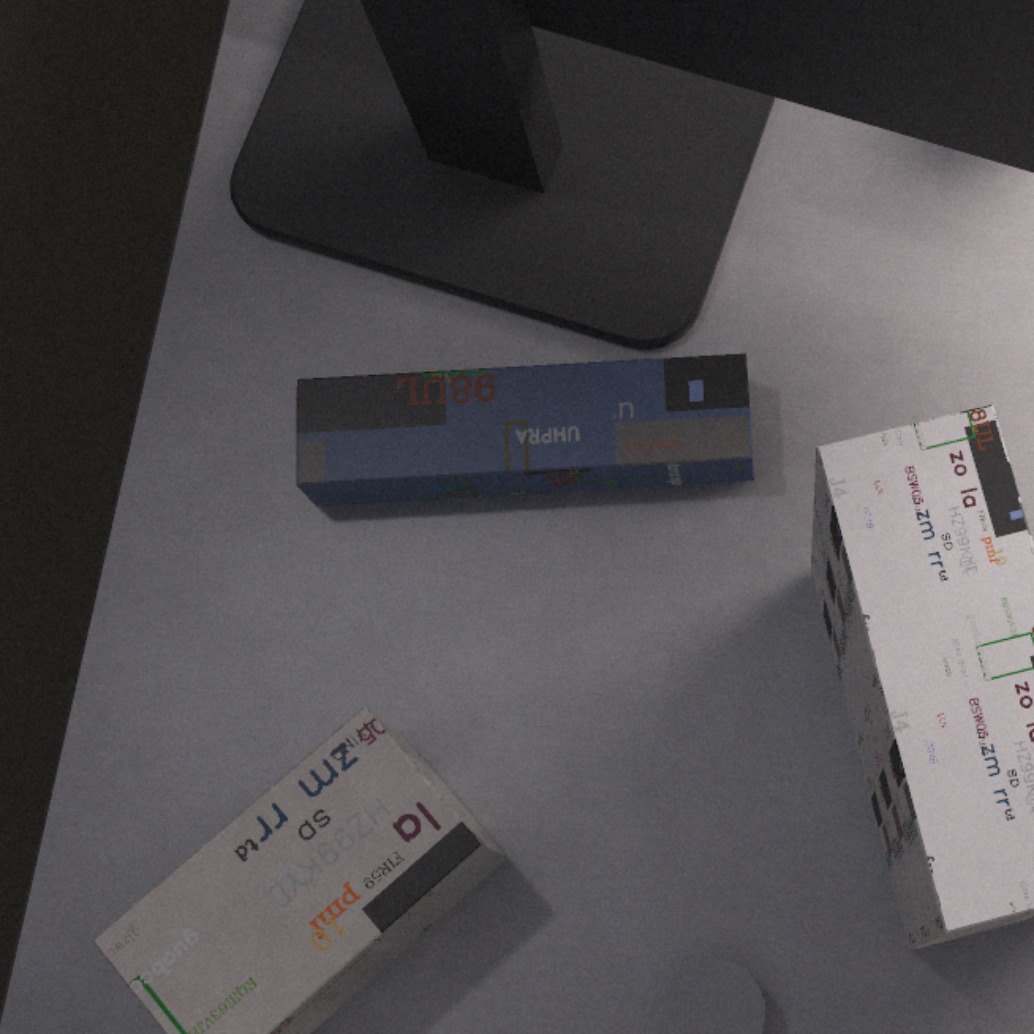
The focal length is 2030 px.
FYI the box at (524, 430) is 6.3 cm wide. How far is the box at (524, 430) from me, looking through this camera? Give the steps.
True span ≈ 6.3 cm, as given
Endpoints: (518, 368), (525, 492)
Apparent span = √((525 − 518)² + (492 − 368)²) = 124 px
Depth = focal length × true span ÷ apparent span = 2030 × 6.3 ÷ 124 = 103.1 cm
